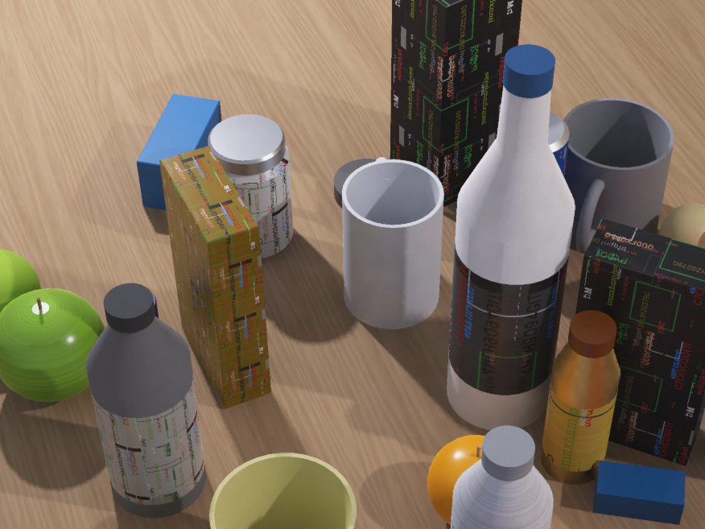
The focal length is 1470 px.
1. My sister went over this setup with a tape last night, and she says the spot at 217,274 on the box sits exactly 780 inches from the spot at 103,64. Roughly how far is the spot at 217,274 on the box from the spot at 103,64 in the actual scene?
About 18 inches, going by the photo. Is 780 inches a typo?
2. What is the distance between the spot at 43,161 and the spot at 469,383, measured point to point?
17.9 inches
